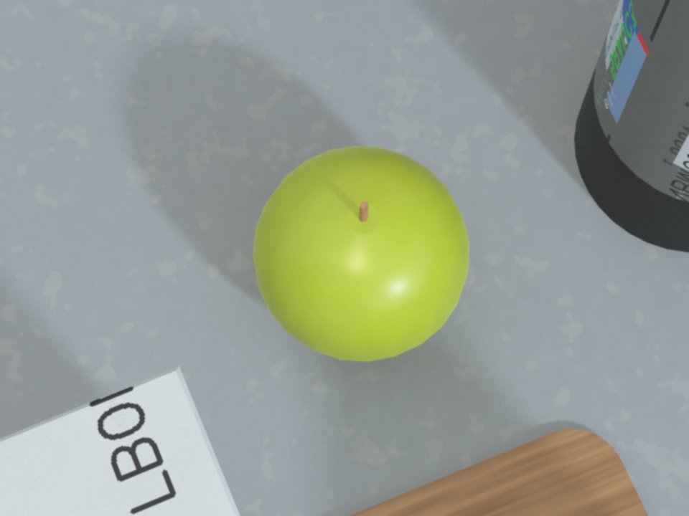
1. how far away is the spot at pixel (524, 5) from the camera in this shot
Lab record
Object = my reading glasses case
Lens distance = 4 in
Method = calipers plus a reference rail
20.6 in
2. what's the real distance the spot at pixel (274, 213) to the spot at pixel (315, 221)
0.6 in
